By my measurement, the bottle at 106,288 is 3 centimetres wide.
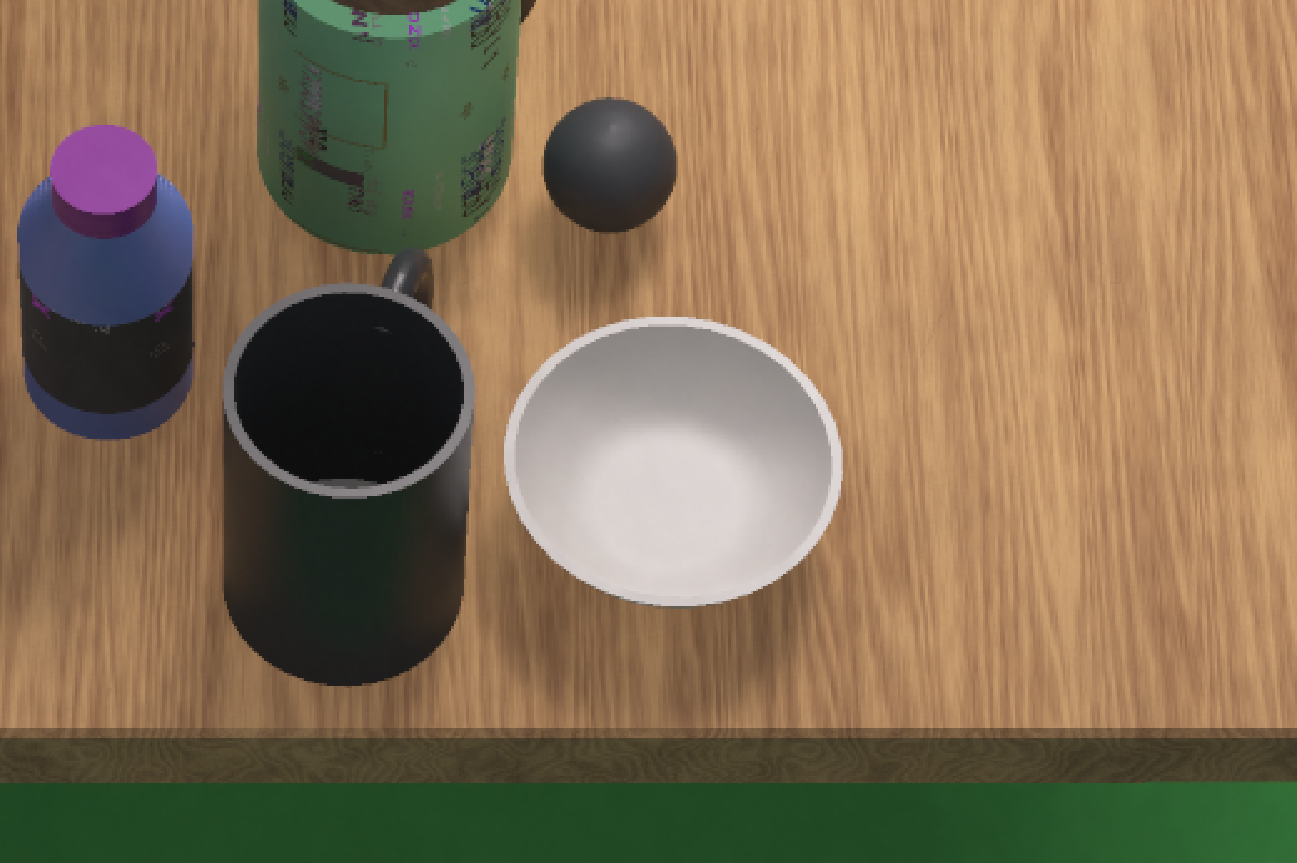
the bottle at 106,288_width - 3 centimetres
